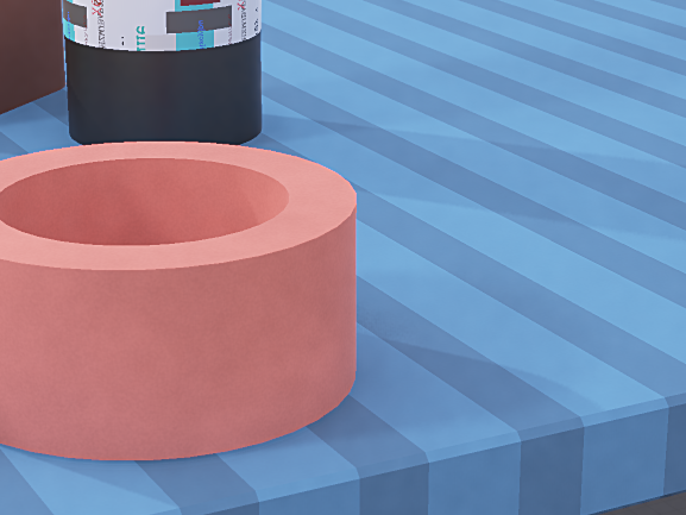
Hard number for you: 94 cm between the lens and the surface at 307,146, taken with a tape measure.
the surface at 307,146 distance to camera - 94 cm
